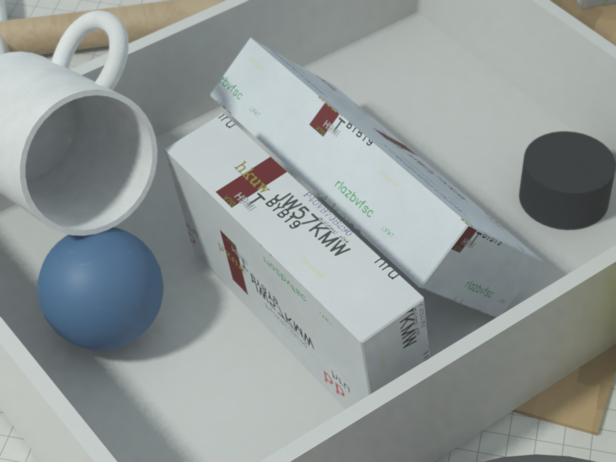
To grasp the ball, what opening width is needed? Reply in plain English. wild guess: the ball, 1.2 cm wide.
Looks like 6.5 cm.
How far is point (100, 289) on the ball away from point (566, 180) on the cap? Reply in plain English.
Estimated: 27.8 cm.
